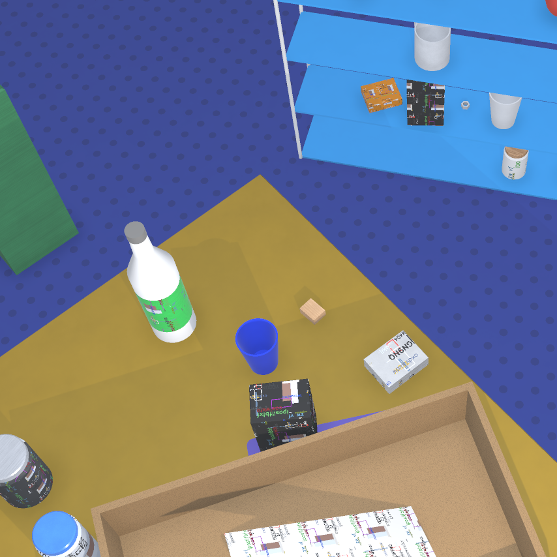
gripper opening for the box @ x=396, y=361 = 0.09 m
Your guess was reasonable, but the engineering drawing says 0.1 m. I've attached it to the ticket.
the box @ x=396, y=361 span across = 0.1 m
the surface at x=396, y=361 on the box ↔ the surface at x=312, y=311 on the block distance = 0.2 m
